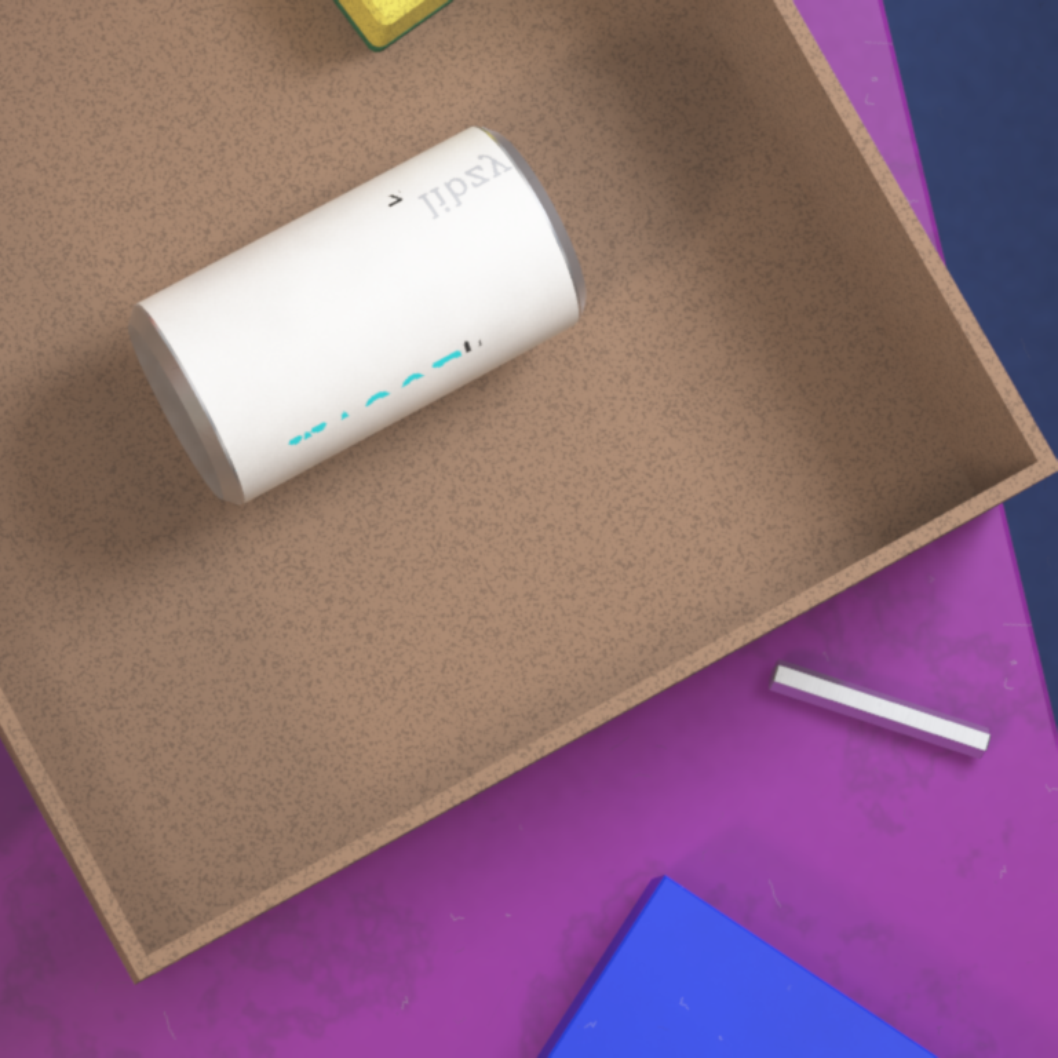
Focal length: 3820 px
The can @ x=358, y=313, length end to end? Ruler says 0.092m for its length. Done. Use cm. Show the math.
Real size ~ 9.2 cm (your figure)
Answer: 9.2 cm
